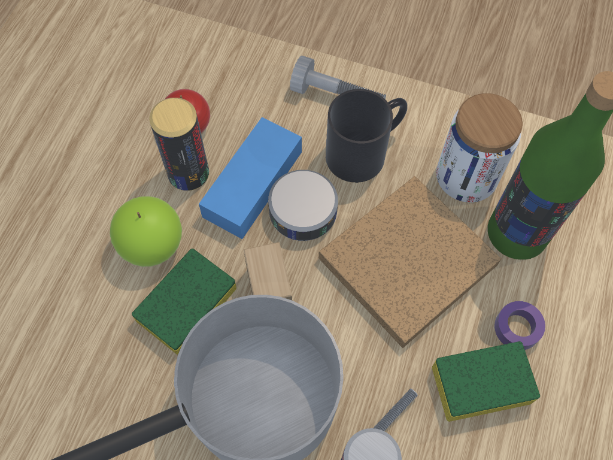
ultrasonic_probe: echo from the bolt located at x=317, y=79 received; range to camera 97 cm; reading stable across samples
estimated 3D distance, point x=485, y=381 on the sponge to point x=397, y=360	10 cm.
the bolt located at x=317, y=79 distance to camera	97 cm.
